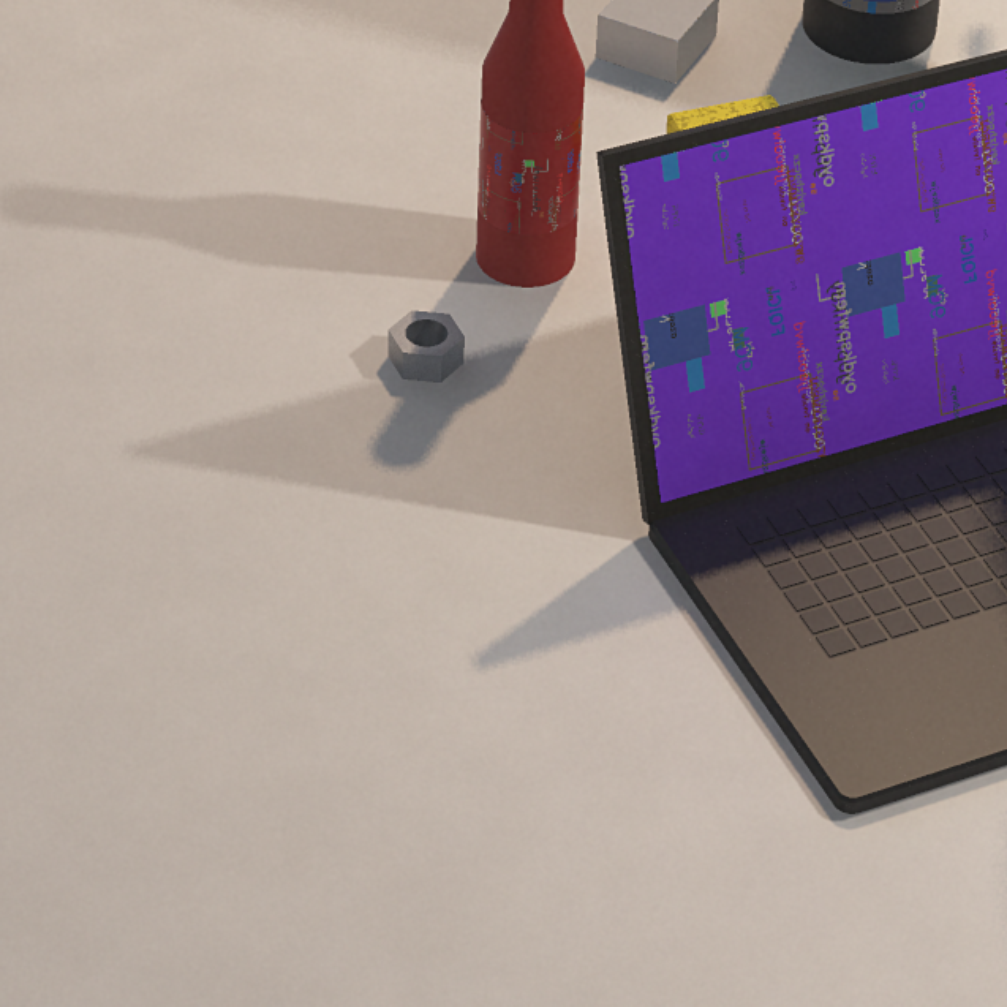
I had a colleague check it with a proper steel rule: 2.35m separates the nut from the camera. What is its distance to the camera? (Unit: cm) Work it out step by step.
Depth = 235.0 cm (from the question)
There's nothing to calculate: the depth is 235.0 cm.
